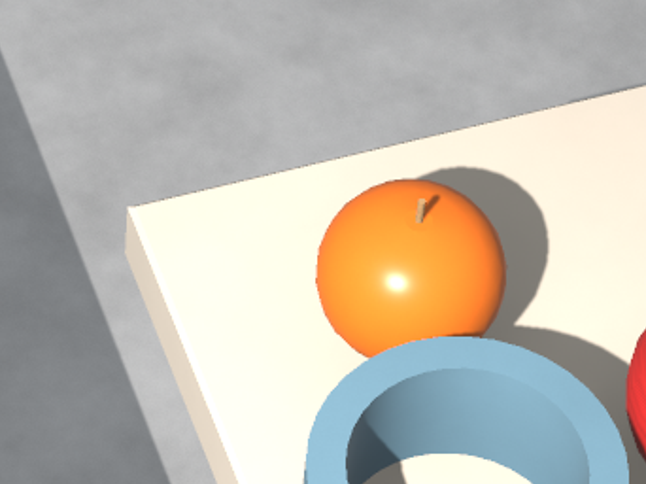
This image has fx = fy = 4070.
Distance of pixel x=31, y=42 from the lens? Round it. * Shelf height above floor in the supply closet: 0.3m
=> 2.4m or so.
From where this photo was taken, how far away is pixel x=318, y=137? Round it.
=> That's 2.4m.
